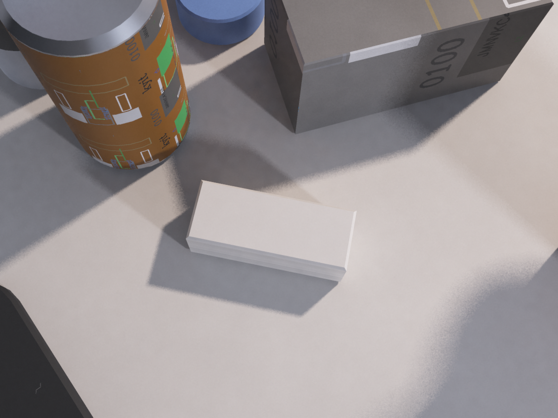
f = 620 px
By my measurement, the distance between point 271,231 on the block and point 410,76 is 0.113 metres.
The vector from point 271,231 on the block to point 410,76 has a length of 0.113 metres.
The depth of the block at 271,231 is 0.312 metres.
